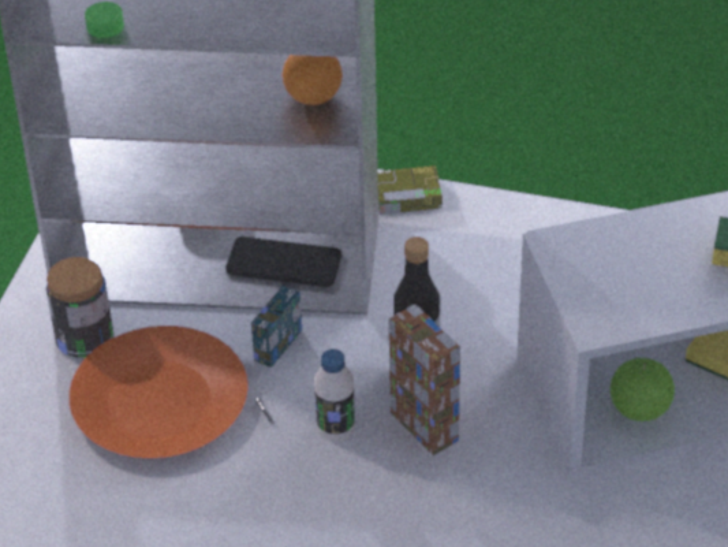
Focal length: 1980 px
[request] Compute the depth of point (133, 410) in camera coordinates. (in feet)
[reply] ~8.4ft
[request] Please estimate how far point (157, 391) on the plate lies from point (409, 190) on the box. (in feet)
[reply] ~1.6ft
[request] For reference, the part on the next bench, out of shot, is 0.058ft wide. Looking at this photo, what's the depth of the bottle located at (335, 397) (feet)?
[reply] ~8.1ft
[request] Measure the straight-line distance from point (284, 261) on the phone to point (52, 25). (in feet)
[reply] ~1.7ft
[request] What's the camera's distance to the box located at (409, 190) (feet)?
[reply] ~9.3ft
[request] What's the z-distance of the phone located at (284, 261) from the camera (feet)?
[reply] ~9ft
